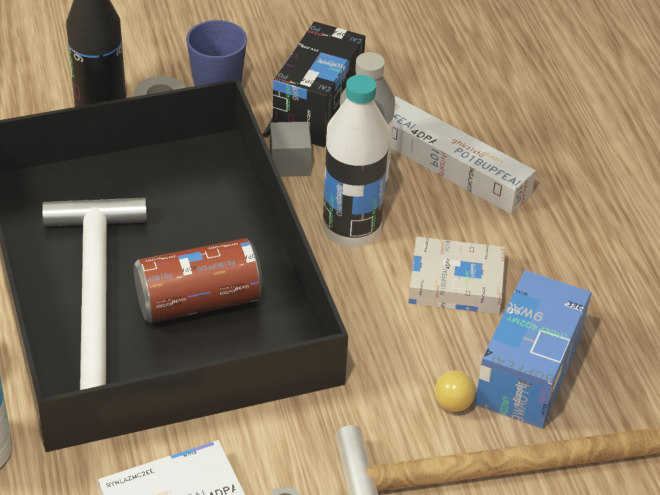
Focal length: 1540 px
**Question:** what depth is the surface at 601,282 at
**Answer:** 5.4 ft.

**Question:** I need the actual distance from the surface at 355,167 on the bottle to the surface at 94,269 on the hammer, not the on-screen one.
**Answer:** 1 ft.

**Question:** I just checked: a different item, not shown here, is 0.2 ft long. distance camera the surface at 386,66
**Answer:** 6.2 ft.

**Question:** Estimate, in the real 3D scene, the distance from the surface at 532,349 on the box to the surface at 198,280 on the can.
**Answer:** 1.1 ft.

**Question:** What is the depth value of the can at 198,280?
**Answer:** 5.1 ft.

